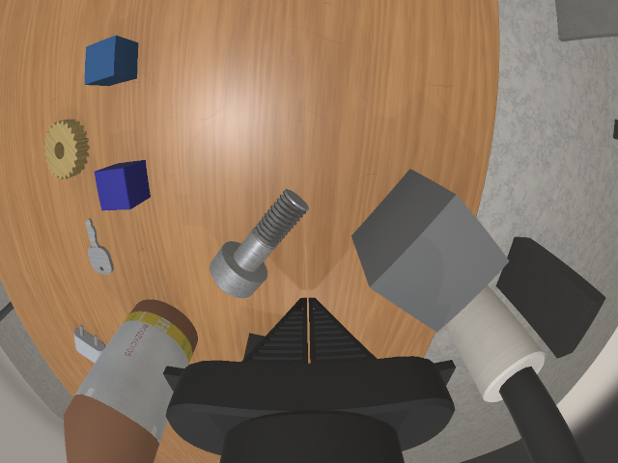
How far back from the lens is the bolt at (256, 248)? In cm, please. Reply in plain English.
I'd estimate 13.4 centimetres.
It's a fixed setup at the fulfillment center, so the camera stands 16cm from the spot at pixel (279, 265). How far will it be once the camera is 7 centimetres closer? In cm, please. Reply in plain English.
It works out to 9 centimetres.
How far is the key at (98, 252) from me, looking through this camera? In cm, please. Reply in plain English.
It's 15.3 centimetres away.
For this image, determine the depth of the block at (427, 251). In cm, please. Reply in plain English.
It's 10 centimetres away.
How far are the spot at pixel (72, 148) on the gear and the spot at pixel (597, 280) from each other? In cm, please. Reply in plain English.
287.8 centimetres
